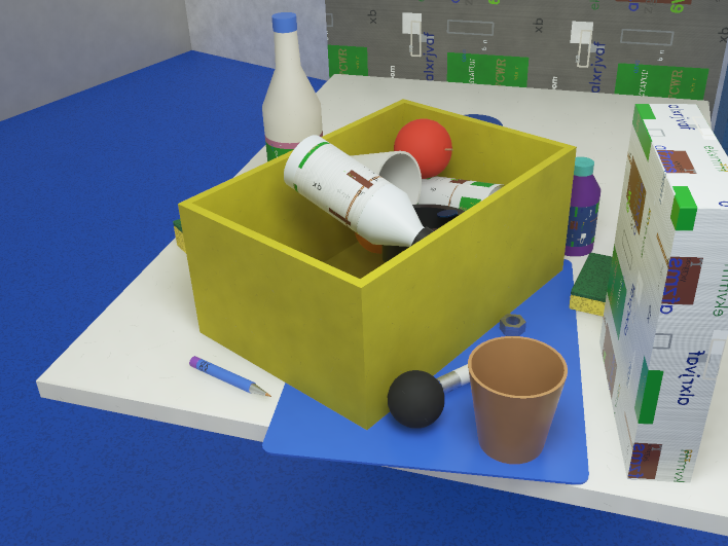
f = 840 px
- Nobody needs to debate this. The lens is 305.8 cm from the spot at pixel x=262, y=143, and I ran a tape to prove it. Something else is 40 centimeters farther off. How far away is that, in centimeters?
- 345.8 centimeters
